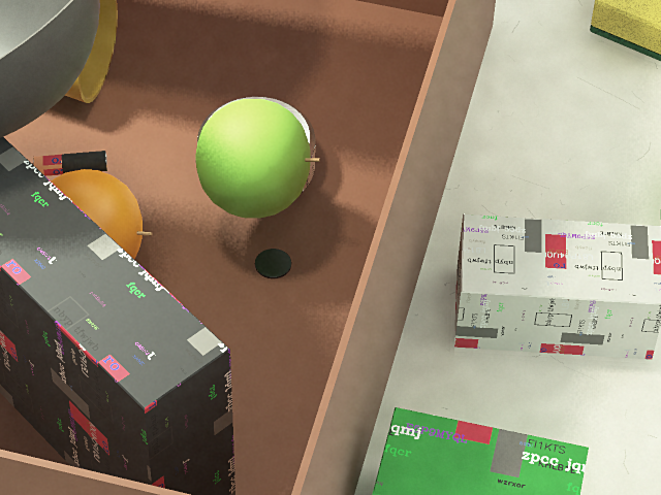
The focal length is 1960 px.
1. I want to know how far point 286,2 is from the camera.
About 153.6 cm.
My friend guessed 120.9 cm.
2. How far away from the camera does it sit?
About 153.6 cm.
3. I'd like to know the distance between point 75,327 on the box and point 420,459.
About 22.7 cm.
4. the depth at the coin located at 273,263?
About 137 cm.
